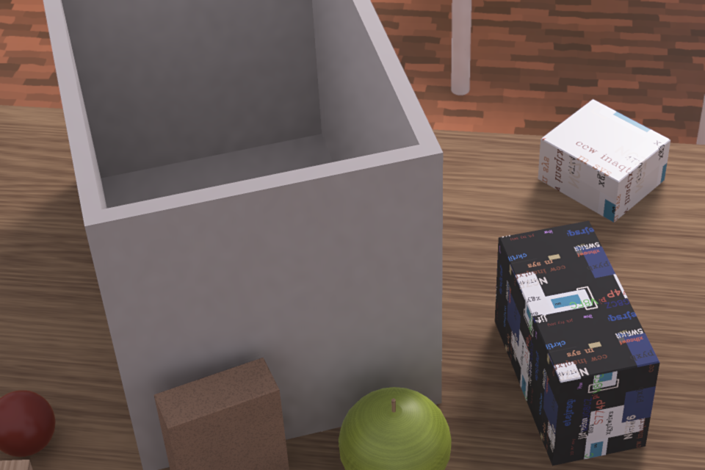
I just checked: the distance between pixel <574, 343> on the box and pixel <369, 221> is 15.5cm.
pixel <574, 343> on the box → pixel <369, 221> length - 15.5cm
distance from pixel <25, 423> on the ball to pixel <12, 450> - 2.1cm
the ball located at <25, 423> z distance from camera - 89cm
